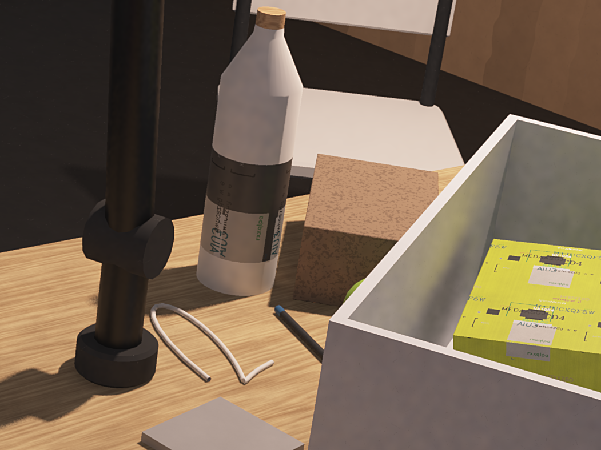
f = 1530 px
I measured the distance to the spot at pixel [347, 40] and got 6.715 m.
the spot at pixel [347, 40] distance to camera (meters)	6.715
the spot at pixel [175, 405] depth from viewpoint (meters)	1.937
